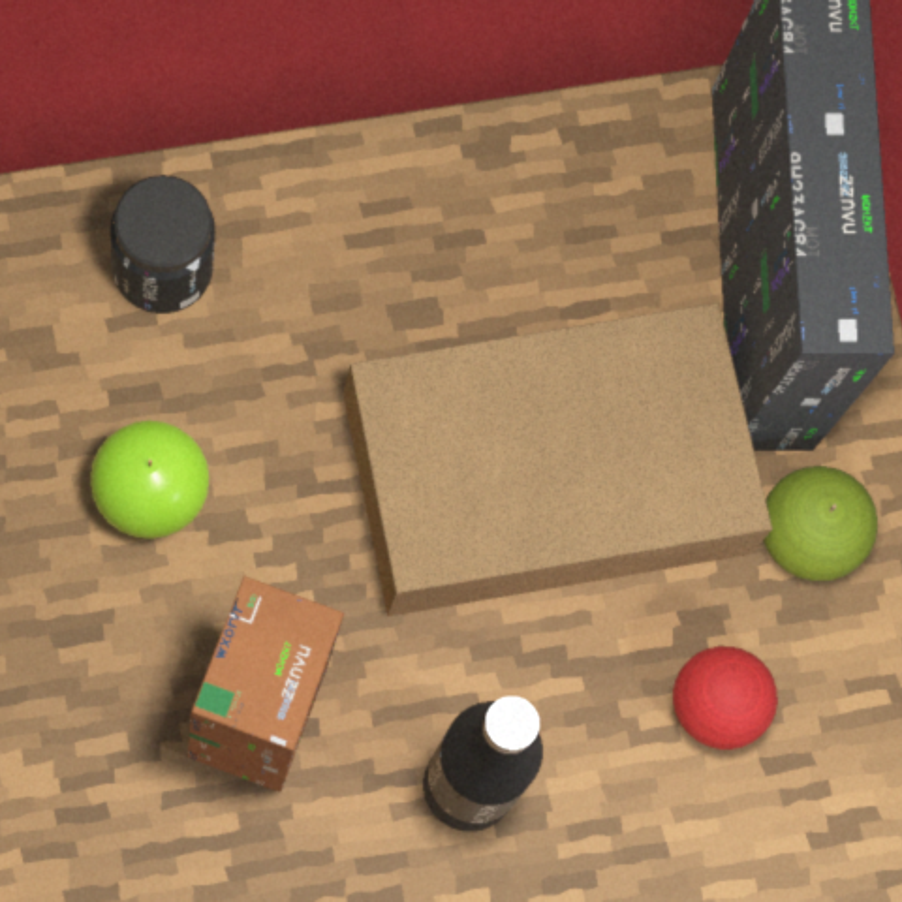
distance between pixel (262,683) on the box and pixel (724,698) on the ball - 0.31 m.
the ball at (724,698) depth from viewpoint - 1.81 m.
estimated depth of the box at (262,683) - 1.71 m.
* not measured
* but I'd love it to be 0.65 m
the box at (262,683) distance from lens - 1.71 m.
